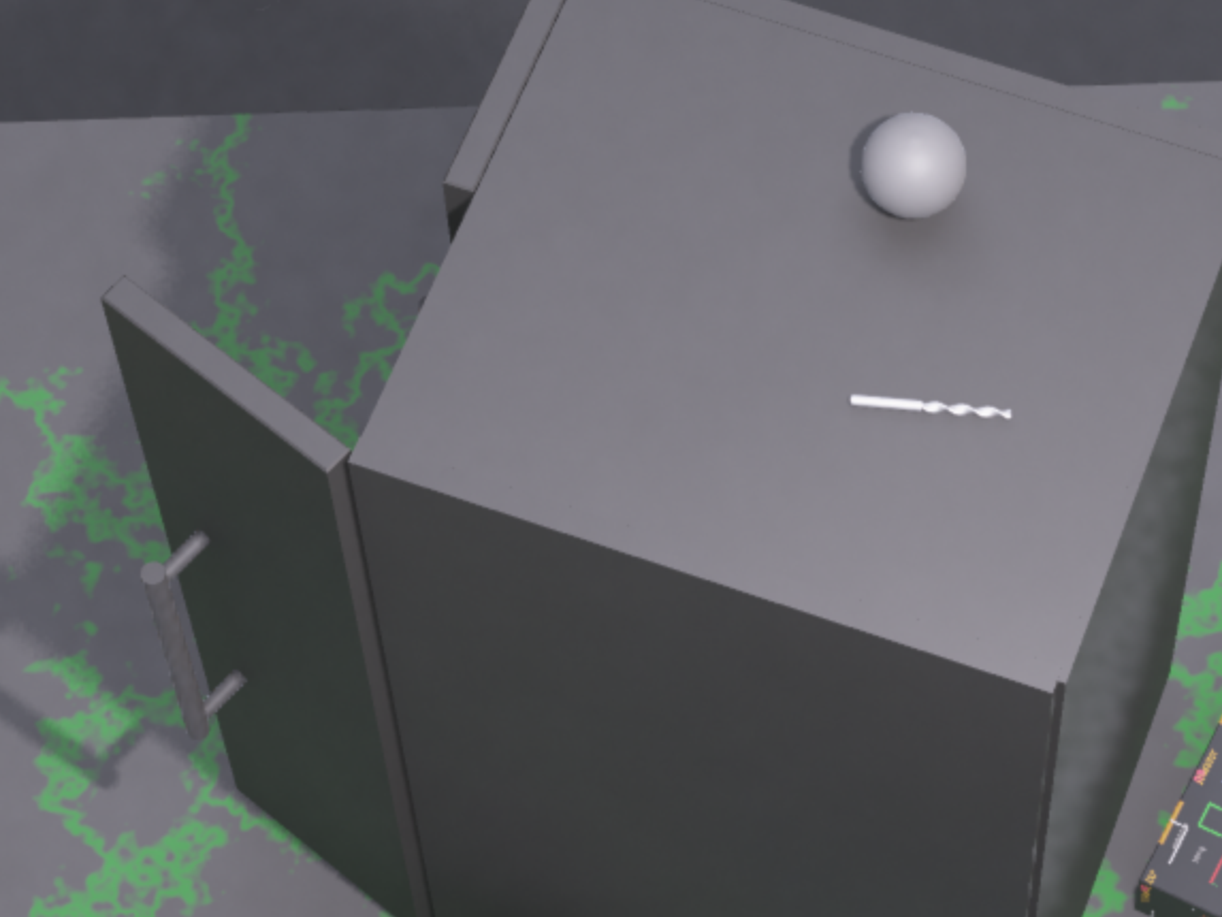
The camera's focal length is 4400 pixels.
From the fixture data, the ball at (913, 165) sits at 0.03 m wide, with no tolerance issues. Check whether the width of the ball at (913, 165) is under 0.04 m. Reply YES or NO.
YES

